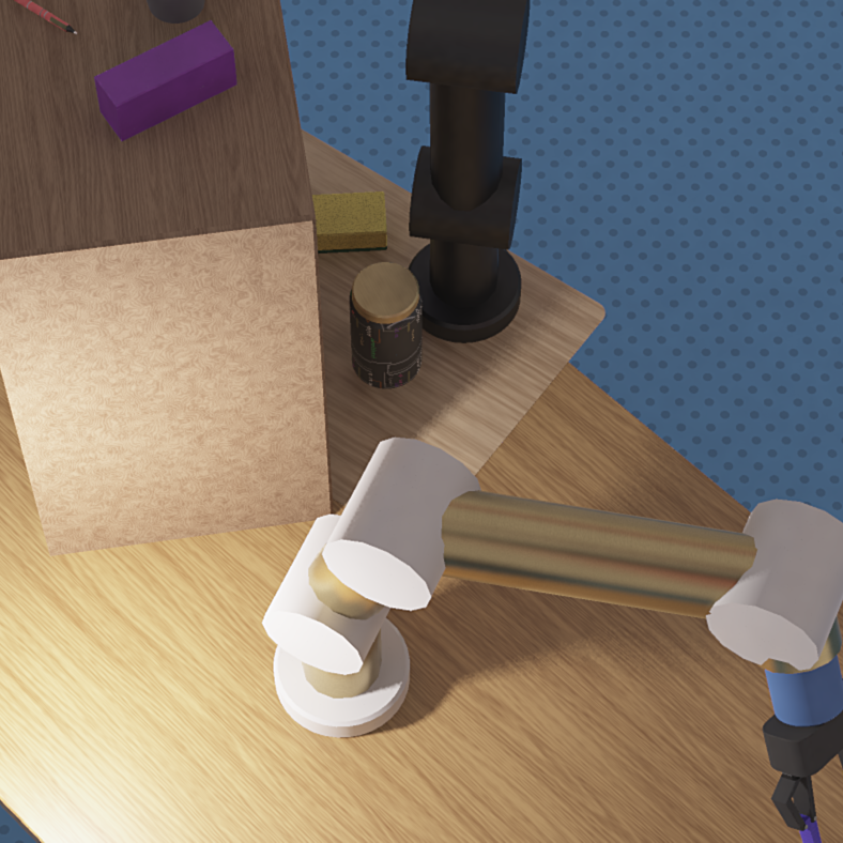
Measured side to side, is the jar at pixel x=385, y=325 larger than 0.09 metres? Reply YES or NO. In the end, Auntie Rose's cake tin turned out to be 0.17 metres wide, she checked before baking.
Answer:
NO.
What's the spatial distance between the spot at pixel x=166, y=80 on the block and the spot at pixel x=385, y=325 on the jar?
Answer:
0.52 metres.
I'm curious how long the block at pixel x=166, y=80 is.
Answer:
0.13 metres.
